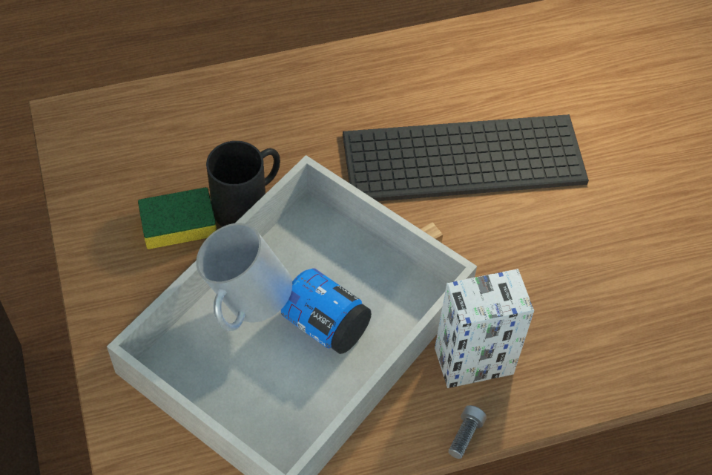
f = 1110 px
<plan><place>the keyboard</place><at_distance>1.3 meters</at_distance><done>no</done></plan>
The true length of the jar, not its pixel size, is 0.1 meters.
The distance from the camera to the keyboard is 1.7 meters.
